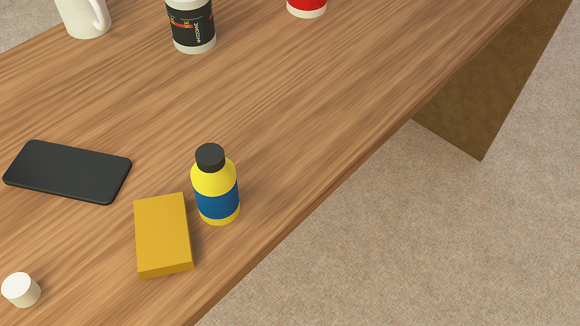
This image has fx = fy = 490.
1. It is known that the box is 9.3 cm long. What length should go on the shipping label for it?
It's 9.3 cm long.
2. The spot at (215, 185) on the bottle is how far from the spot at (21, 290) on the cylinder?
22.1 cm
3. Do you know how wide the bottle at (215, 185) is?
4.6 cm wide.
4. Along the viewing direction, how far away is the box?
The camera is 53.7 cm from the box.
